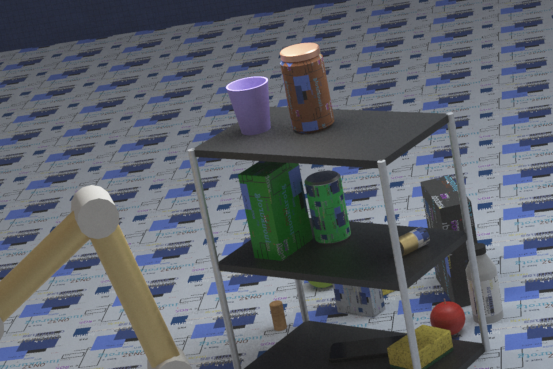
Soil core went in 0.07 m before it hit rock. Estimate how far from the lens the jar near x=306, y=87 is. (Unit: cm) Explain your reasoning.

Real span ≈ 7.3 cm
Opposite edges: (285, 91), (327, 84)
Apparent span = sqrt((327 - 285)^2 + (91 - 84)^2) = 43 px
Focal length ≈ 1710 px
Depth = focal length * real span / apparent span = 1710 * 7.3 / 43 = 290.3 cm
